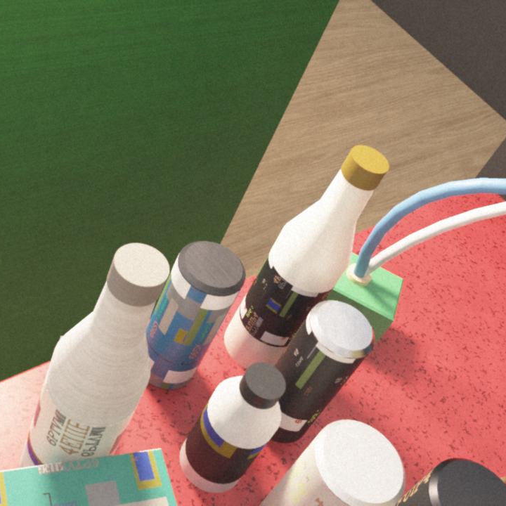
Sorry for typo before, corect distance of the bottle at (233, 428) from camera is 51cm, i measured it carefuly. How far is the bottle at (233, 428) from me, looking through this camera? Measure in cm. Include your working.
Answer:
Distance = 51.0 cm (as stated)
So the depth is 51.0 cm.
